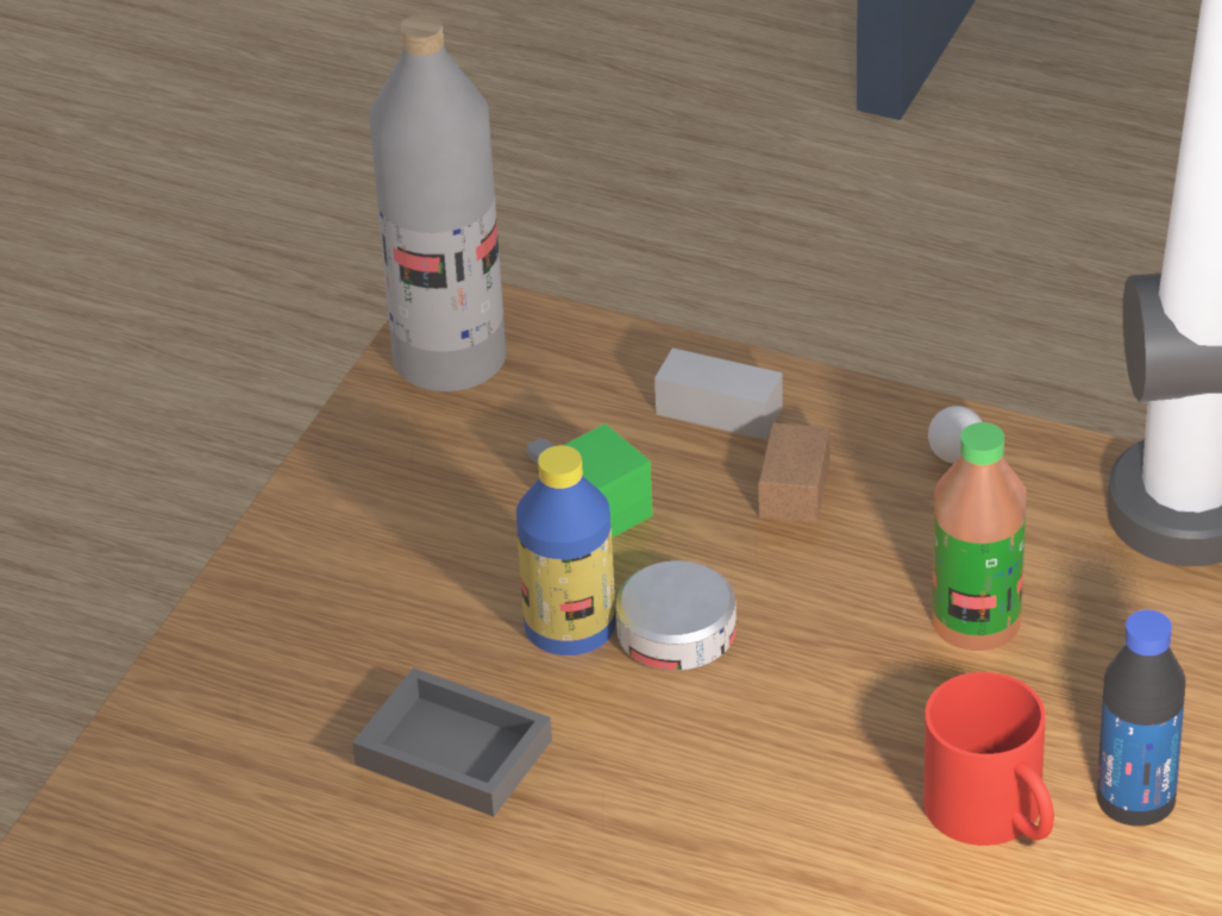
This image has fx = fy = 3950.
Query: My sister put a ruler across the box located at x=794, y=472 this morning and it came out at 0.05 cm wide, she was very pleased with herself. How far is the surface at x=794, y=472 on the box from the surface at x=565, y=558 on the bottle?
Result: I get 0.23 meters.
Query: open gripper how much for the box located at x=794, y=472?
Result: I think there's been a mix-up: it looks like 0.05 meters, not 0.05 cm.
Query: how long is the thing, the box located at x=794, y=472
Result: My estimate is 0.07 meters.
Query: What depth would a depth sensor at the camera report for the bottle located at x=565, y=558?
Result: The bottle located at x=565, y=558 sits about 2.75 meters away.
